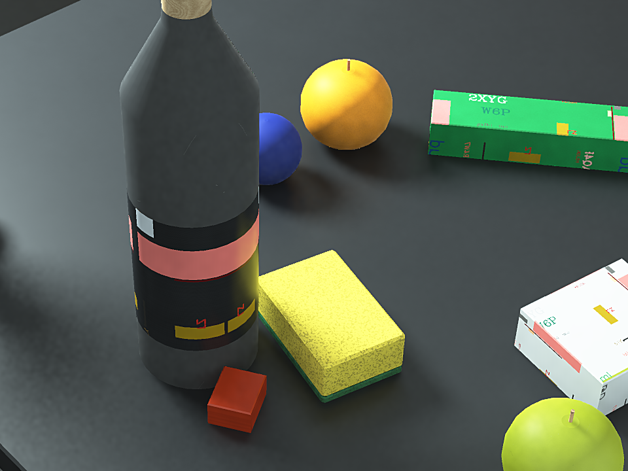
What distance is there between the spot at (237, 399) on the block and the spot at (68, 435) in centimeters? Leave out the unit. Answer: 11.9
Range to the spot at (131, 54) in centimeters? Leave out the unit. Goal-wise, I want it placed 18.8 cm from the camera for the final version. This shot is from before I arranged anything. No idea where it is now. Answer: 134.1
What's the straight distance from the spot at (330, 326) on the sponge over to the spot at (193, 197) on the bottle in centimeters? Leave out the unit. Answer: 17.1
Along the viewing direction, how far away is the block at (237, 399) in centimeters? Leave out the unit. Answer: 100.6
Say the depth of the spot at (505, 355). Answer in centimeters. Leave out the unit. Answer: 107.3
